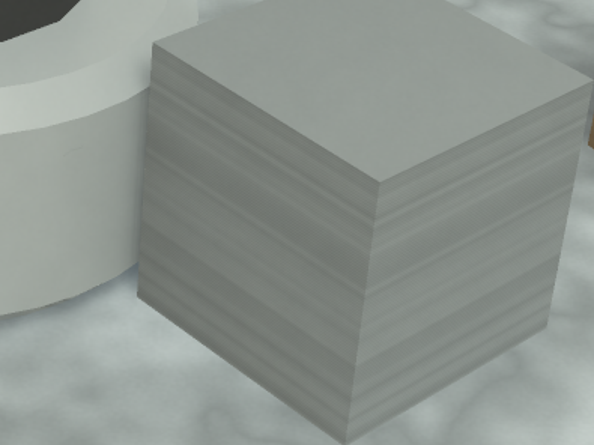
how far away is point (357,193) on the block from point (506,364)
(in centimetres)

4.6 centimeters

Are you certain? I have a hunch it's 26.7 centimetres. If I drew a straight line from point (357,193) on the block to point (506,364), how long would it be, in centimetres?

4.6 centimeters

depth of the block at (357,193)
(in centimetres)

23.8 centimeters

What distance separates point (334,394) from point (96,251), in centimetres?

3.8 centimeters

